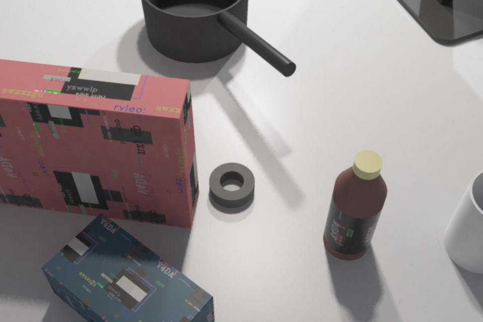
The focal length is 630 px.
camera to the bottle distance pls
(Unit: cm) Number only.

69.2

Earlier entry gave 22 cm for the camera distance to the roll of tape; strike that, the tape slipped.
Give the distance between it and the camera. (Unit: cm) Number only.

81.9

